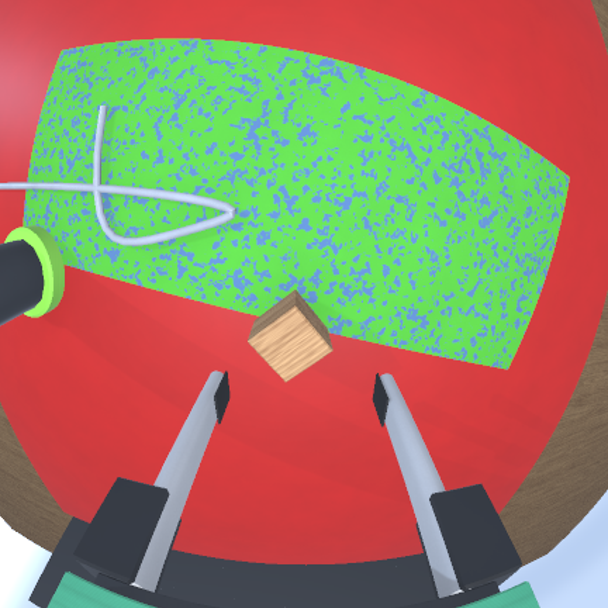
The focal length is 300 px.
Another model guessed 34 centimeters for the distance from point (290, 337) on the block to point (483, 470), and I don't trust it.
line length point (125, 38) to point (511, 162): 35.4 centimeters
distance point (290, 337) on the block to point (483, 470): 34.8 centimeters
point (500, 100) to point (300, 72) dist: 17.4 centimeters
